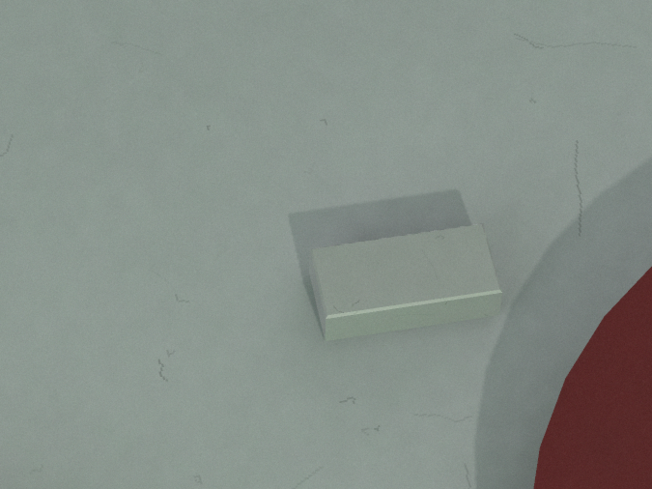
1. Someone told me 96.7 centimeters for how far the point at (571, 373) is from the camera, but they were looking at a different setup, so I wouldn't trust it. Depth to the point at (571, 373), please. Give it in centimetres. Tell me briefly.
Approximately 74.4 cm.
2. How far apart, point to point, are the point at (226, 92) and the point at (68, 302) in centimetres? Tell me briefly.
The distance is about 8.7 cm.
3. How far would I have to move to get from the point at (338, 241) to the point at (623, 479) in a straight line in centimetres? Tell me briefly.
Looks like 11.5 cm.
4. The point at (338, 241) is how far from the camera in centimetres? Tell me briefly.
79.7 cm or so.
